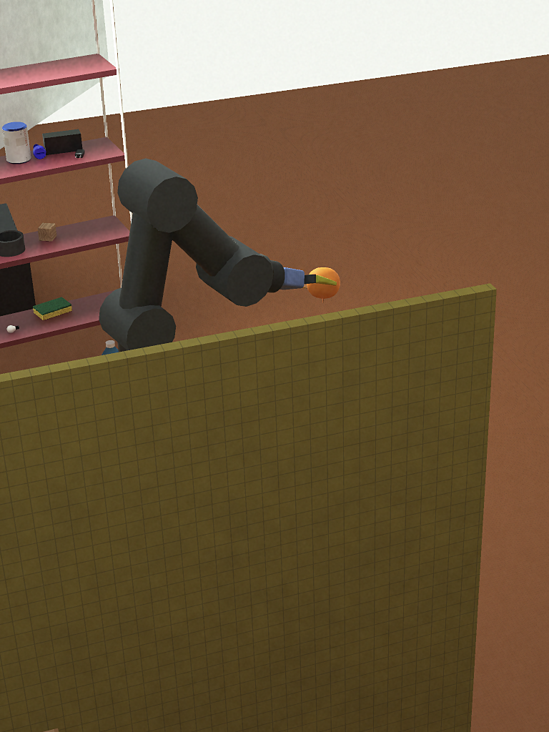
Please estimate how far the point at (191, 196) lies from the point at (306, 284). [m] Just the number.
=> 0.45
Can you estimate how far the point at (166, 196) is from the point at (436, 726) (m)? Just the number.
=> 1.05
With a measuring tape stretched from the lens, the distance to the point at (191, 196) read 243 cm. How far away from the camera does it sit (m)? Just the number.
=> 2.43
